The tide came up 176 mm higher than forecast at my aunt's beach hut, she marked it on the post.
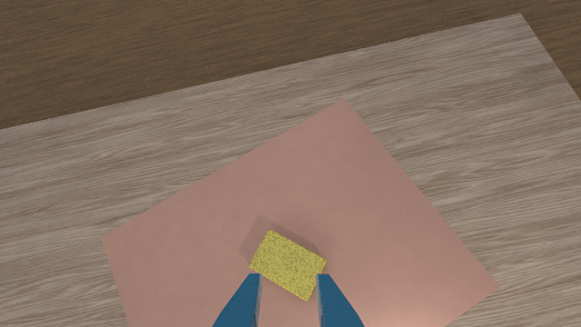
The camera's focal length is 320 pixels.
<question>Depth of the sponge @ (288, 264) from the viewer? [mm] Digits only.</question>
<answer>452</answer>
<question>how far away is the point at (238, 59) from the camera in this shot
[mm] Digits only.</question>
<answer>1458</answer>
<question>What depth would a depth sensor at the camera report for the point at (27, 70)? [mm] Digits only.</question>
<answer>1570</answer>
